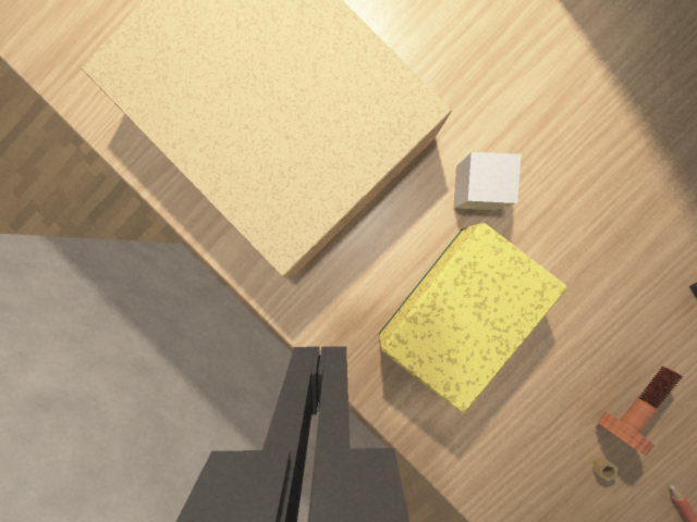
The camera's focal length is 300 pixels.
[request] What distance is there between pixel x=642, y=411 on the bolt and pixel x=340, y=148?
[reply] 27.4 cm
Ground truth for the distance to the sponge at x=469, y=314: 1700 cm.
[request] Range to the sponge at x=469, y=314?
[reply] Roughly 19.4 cm. The 1700 cm figure must have the wrong number or unit.
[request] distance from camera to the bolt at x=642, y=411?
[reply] 20.9 cm
